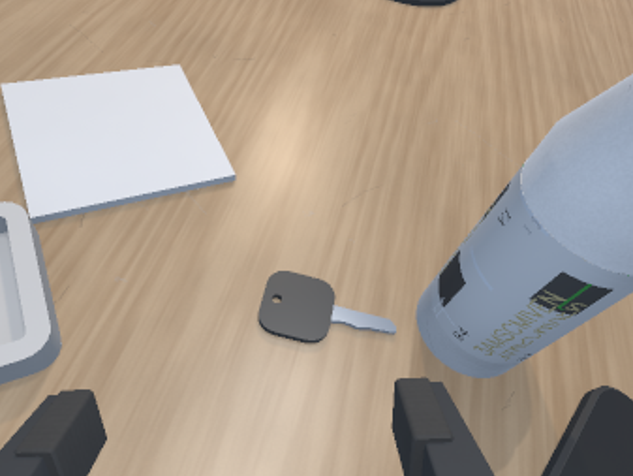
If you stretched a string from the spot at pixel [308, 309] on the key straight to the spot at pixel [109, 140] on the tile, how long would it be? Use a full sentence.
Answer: A string stretched from the spot at pixel [308, 309] on the key to the spot at pixel [109, 140] on the tile would measure 119 millimetres.
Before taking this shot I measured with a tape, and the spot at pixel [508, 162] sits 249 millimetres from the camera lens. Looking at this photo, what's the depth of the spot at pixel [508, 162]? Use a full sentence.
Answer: In camera coordinates, the spot at pixel [508, 162] has a depth of 249 millimetres.
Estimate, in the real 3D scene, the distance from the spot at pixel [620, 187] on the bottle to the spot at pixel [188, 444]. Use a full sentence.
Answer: In the real scene, the spot at pixel [620, 187] on the bottle and the spot at pixel [188, 444] are separated by 134 millimetres, point to point.
